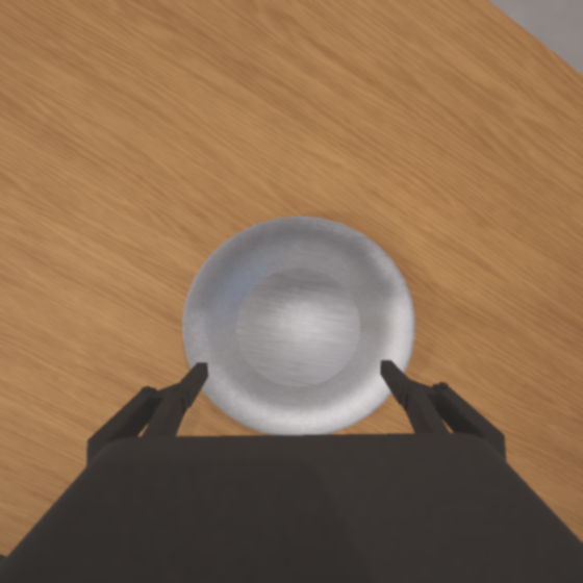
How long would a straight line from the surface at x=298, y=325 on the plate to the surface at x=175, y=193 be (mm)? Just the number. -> 160
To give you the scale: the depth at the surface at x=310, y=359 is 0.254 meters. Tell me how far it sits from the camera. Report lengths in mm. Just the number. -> 254
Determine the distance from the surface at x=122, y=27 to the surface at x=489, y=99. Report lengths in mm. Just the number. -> 296
